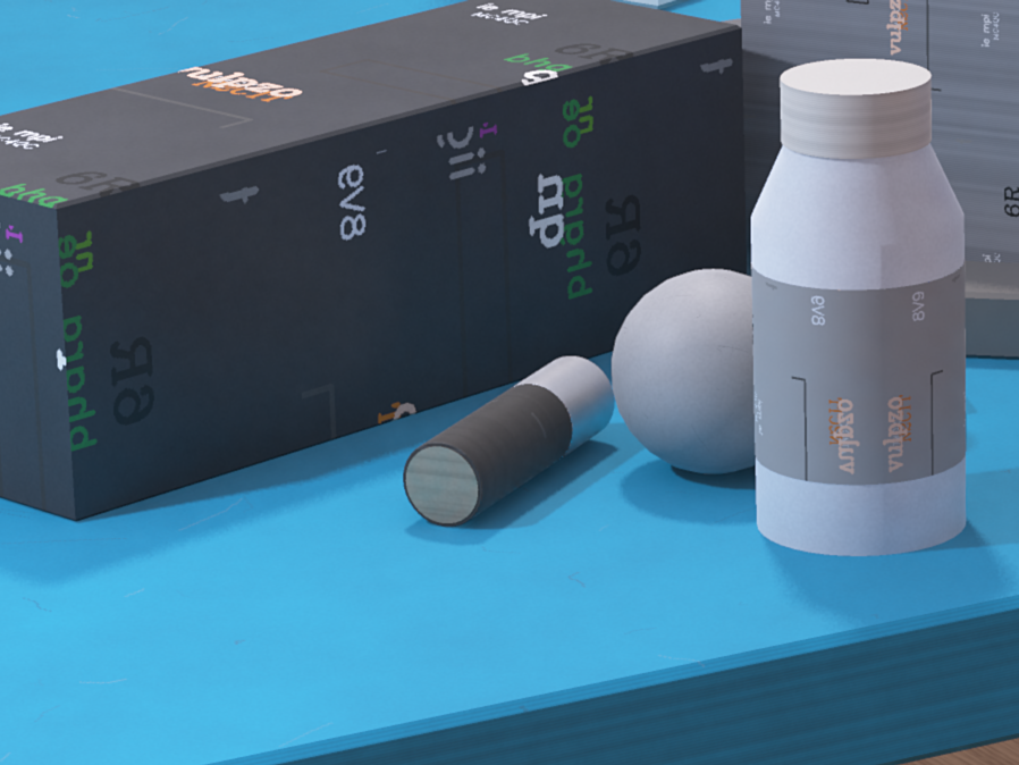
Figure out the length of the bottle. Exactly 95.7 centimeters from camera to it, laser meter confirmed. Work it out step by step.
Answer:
Distance from the camera ≈ 95.7 cm (as stated)
Edges: (858, 59), (858, 555)
Size in the image = 555 − 59 = 496 px
Focal length ≈ 5250 px
Actual size = distance from the camera × size in the image / focal length = 95.7 × 496 / 5250 = 9.0 cm
